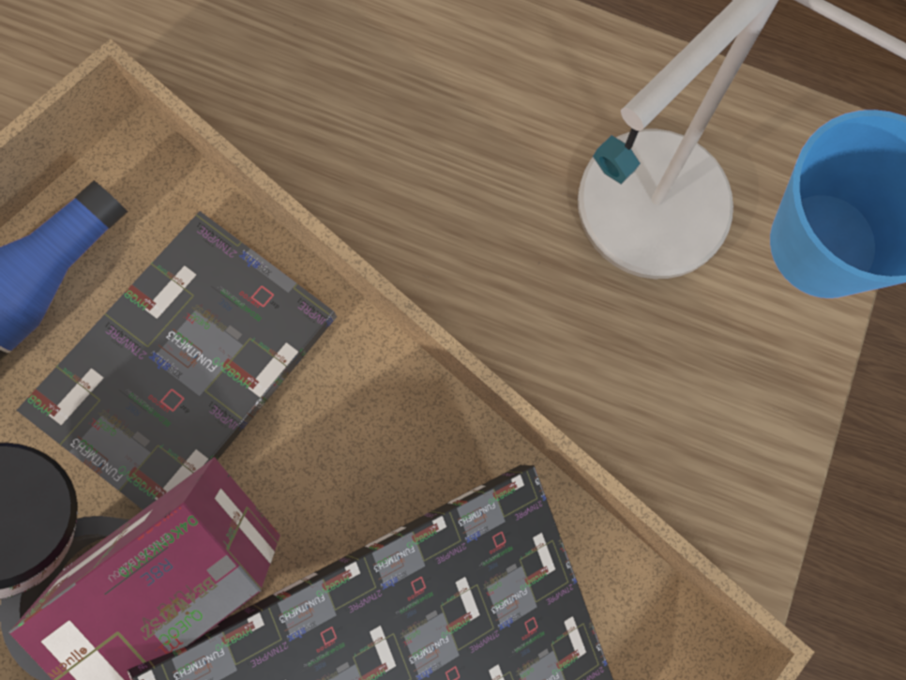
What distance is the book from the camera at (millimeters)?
660
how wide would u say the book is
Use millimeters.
123
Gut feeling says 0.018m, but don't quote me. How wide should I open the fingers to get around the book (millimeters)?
123
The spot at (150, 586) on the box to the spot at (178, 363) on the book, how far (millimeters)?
194
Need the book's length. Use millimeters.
174
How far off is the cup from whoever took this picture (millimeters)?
512
